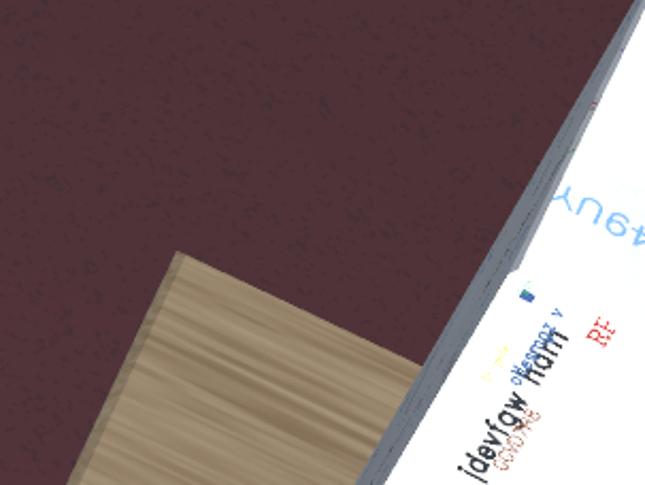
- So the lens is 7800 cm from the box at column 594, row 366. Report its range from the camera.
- 7800 cm can't be right. It looks like about 44.7 cm.
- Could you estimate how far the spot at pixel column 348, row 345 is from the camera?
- about 66 cm
